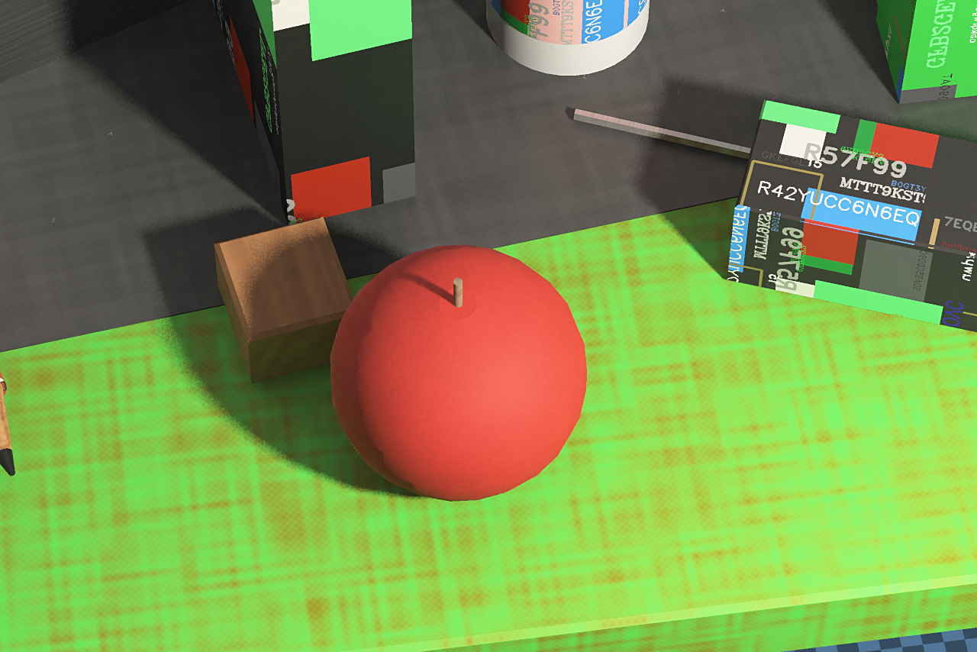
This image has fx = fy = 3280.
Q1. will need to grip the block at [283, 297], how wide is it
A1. 36 millimeters.

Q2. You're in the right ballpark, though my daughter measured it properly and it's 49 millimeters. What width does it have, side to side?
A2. 49 millimeters.

